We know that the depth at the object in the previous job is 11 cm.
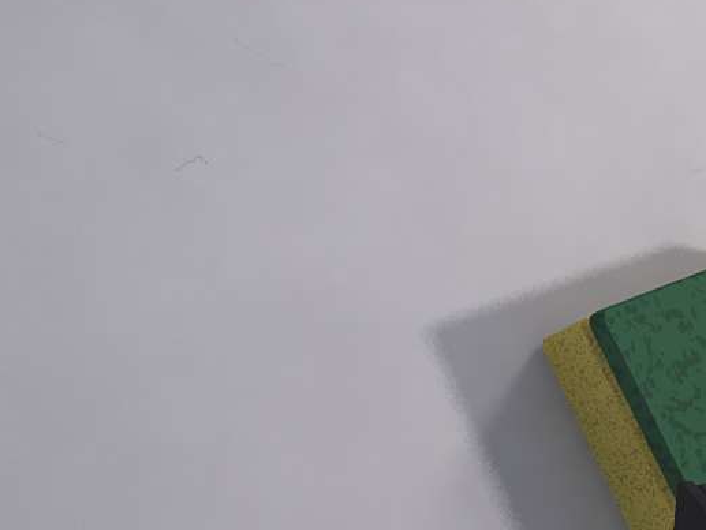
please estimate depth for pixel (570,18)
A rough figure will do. Around 31 cm.
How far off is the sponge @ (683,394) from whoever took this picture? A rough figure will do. It's roughly 22 cm from the lens.
